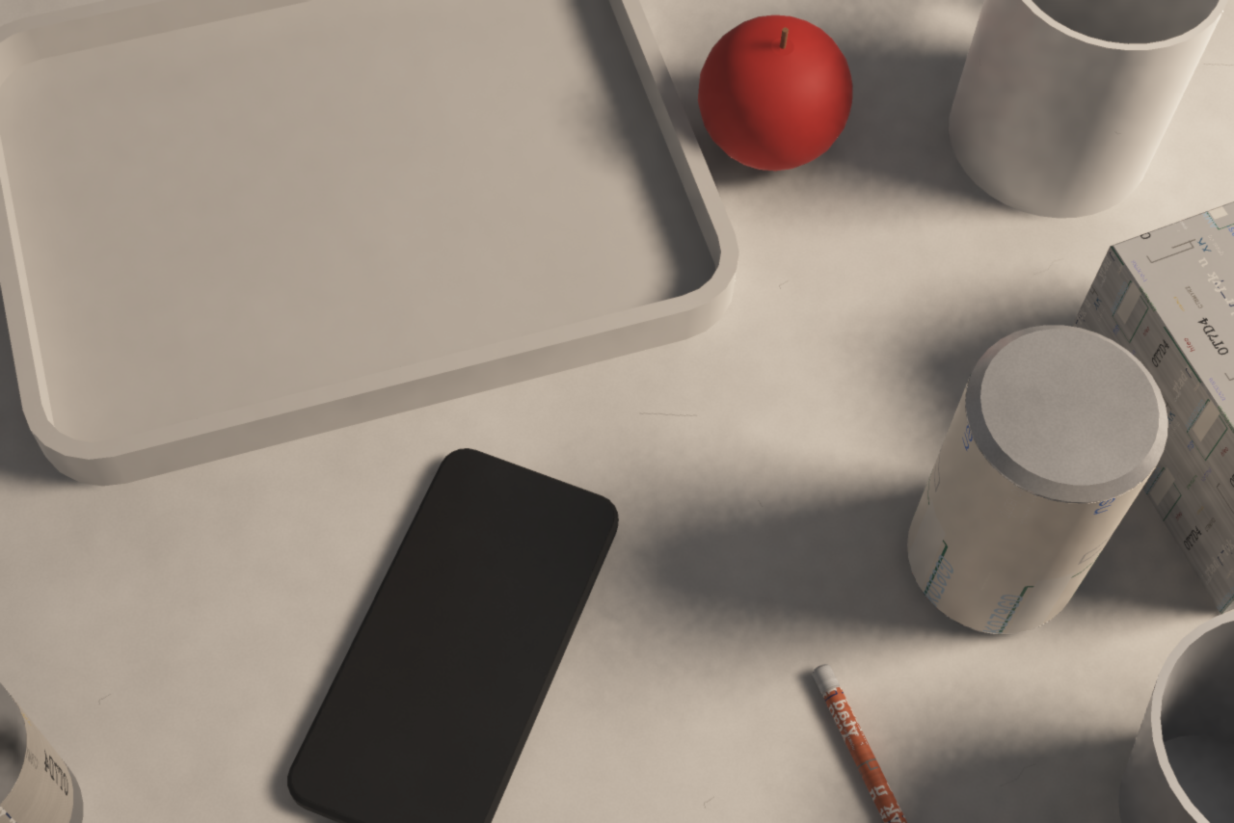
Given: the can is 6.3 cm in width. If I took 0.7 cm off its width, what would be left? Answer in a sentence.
That would be 5.6 cm.
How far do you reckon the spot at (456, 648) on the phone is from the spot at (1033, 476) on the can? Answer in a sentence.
I get 22 cm.
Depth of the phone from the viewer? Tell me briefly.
Depth: 65.3 cm.
